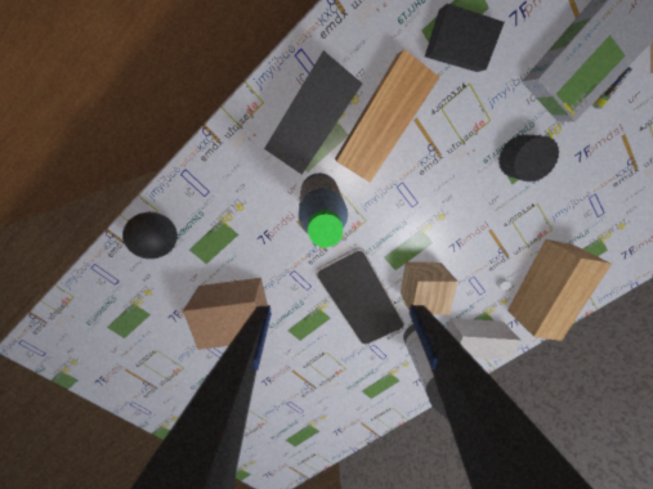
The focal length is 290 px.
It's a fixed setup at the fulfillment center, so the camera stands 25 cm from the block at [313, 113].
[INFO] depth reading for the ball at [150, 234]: 27.6 cm
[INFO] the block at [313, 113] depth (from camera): 25 cm
